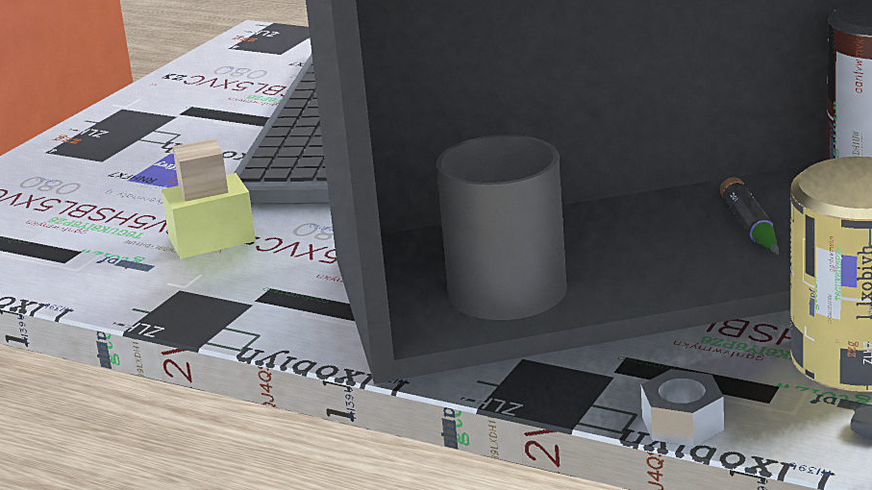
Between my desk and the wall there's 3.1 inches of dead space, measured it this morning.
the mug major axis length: 4.4 inches
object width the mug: 2.7 inches
